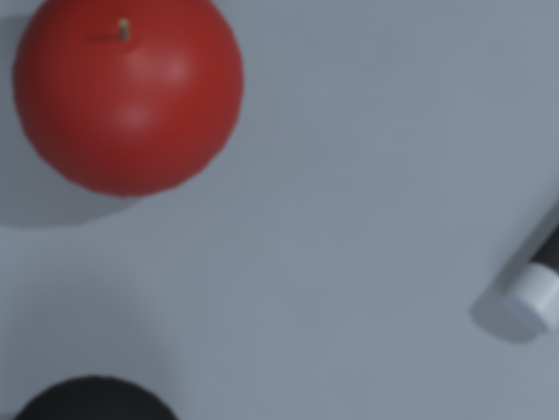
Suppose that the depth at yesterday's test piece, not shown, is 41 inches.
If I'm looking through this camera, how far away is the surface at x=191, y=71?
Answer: 23.3 inches
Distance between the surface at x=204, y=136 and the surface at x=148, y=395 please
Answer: 3.1 inches
